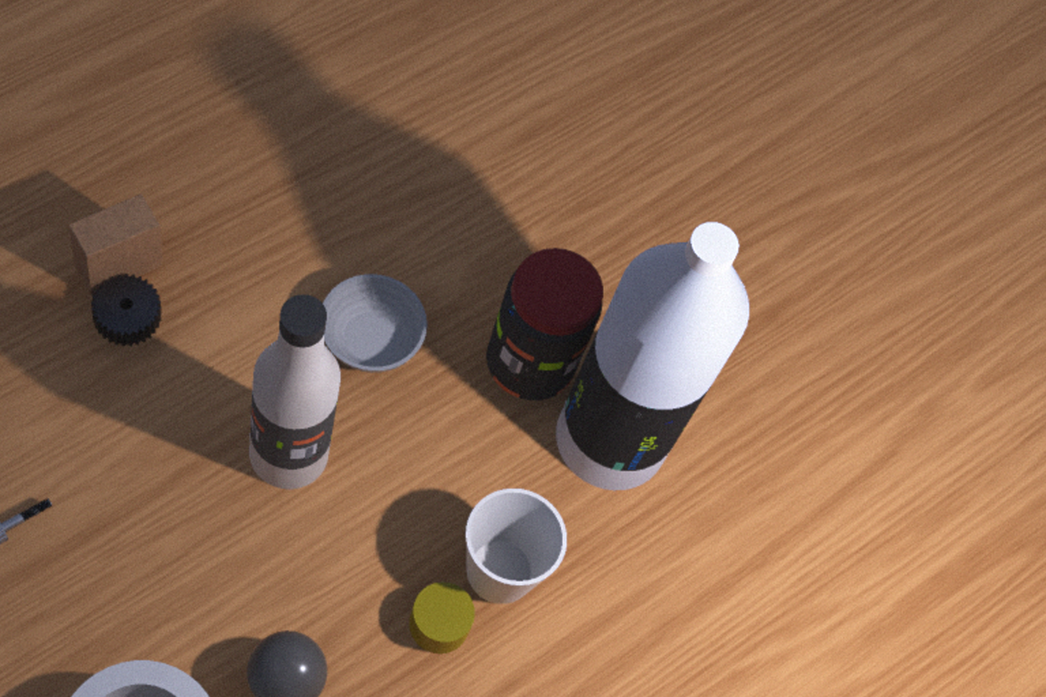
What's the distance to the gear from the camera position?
The camera is 53.3 in from the gear.
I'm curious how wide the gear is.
2 in wide.
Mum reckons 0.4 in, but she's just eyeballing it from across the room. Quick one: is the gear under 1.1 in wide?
no
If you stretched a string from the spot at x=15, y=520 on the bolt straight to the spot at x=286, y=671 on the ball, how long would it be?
Somewhere around 9.2 in.
